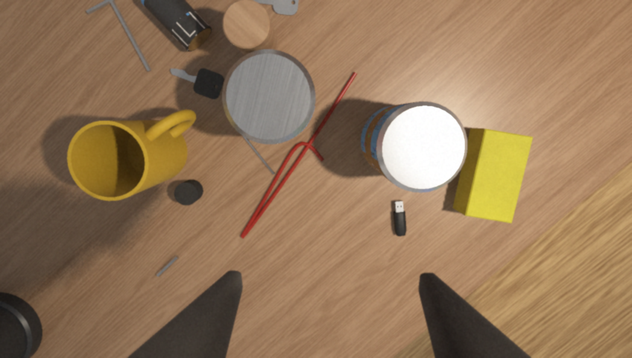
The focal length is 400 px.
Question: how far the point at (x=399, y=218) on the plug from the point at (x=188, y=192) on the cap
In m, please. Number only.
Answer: 0.225

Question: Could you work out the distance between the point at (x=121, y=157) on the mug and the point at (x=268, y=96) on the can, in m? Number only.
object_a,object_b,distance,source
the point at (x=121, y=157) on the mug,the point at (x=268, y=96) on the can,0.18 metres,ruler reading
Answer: 0.18

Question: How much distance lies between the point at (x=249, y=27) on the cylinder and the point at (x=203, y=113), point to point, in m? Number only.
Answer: 0.119

